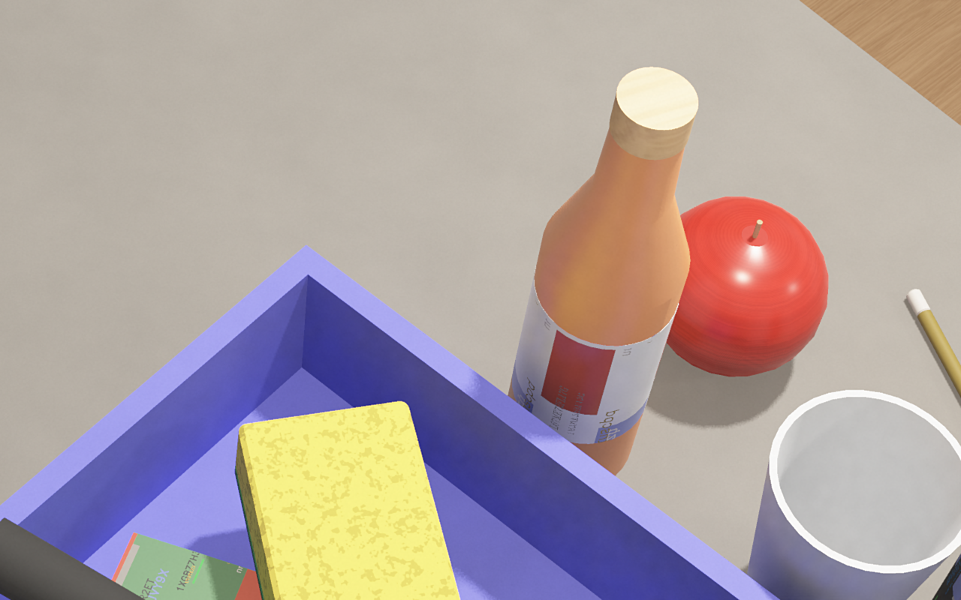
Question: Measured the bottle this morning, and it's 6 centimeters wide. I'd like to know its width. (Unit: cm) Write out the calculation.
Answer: Physical size = 6.0 cm (your figure)
So the width is 6.0 cm.
